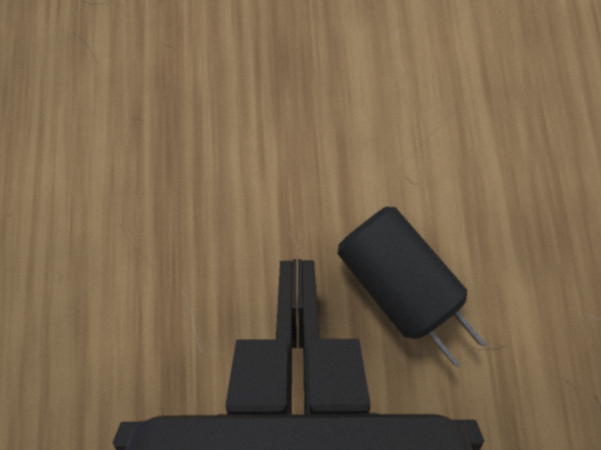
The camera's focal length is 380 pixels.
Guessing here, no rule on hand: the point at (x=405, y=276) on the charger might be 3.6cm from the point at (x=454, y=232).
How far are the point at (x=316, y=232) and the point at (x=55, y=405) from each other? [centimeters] around 14.5cm
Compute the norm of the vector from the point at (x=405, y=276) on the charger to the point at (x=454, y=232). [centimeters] around 4.1cm
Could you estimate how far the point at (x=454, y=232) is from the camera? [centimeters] around 17cm
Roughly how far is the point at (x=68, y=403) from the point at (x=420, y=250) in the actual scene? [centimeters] around 17.1cm
